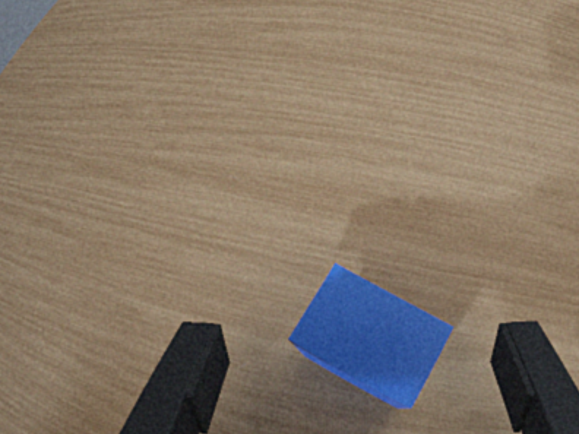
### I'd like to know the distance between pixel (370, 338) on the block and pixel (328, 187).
about 0.079 metres

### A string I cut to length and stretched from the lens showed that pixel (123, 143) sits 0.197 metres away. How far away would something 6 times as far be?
1.182 metres

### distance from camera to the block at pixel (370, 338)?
about 0.106 metres

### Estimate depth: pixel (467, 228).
about 0.155 metres

